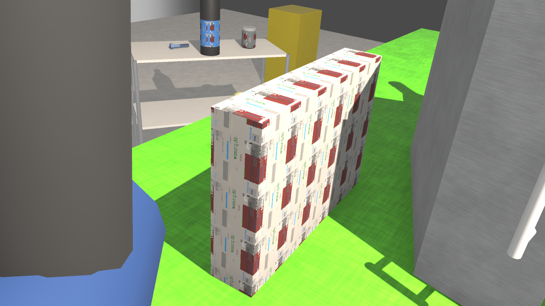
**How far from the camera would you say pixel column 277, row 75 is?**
3.365 meters

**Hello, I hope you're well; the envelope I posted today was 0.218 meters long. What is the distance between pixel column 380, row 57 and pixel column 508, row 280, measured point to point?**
0.296 meters

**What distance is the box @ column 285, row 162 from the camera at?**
0.4 meters

